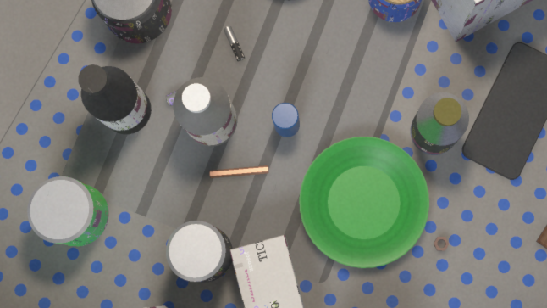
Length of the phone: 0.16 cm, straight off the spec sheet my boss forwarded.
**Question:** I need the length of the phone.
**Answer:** I think there's been a mix-up: it looks like 0.16 m, not 0.16 cm.

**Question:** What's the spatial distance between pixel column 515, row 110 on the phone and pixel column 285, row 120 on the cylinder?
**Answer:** 0.29 m

